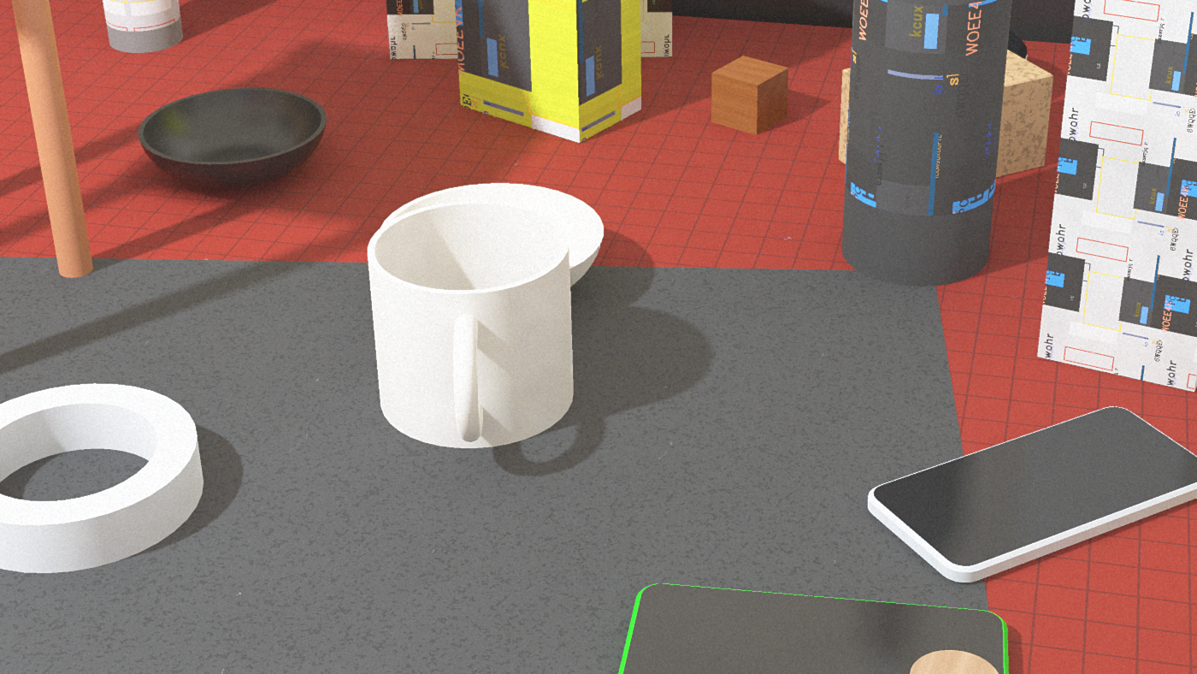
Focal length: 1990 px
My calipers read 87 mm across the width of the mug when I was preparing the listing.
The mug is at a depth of 835 mm.
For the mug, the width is 87 mm.
